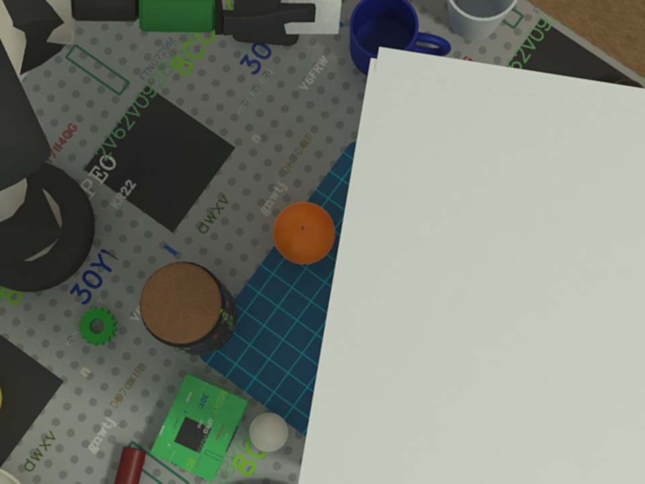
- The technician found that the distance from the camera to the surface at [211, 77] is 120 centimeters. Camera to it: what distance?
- Using the given value, 120 centimeters.
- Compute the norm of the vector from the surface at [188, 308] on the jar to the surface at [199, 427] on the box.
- Straight line: 14.6 centimeters.
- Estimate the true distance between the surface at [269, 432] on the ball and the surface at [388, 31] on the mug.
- Straight line: 39 centimeters.
